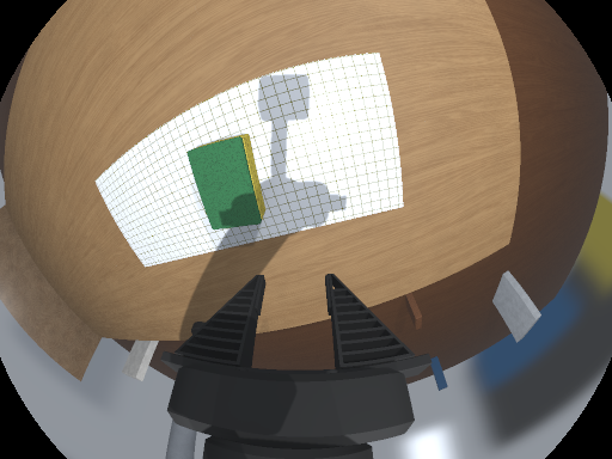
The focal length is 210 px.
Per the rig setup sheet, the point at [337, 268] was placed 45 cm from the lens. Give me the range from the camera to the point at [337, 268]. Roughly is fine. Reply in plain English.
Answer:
The distance from the camera to the point at [337, 268] is 45 cm.
